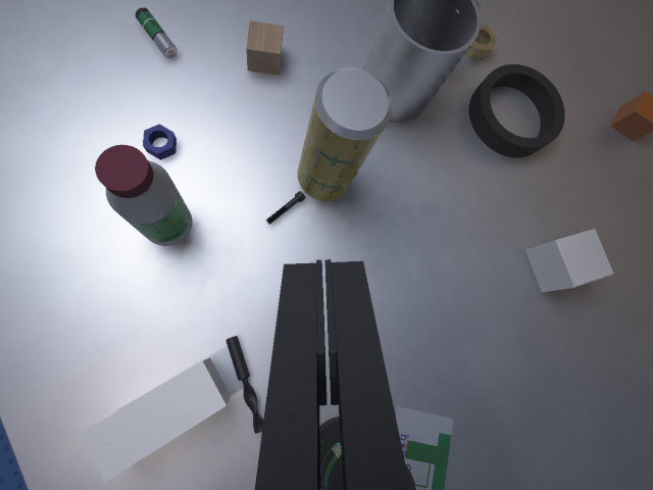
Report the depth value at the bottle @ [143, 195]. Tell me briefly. Maybe 0.25 meters.
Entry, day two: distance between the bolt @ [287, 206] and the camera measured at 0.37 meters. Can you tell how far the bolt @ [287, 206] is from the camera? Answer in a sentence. The stated value is 0.37 meters.
